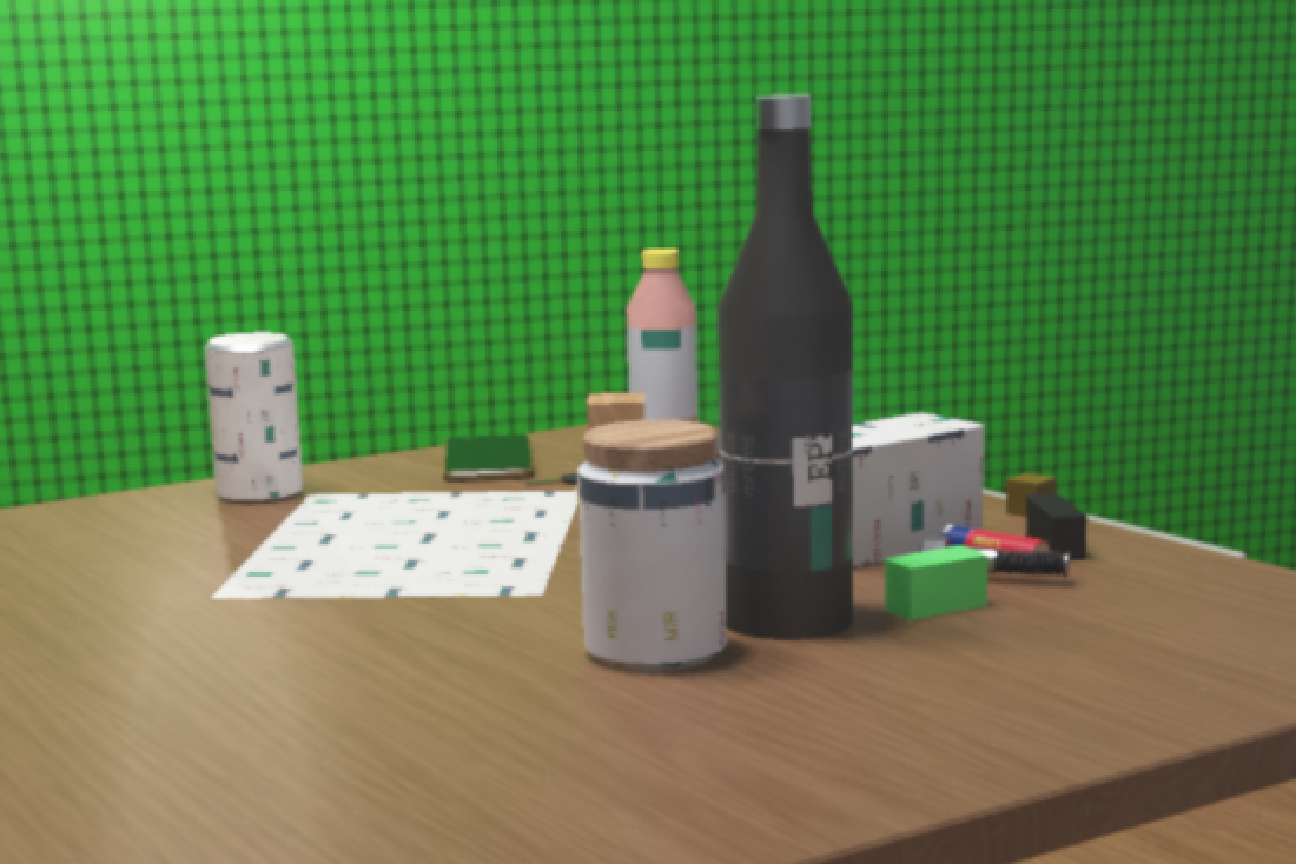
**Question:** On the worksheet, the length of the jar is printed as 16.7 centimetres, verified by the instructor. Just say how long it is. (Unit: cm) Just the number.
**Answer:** 16.7

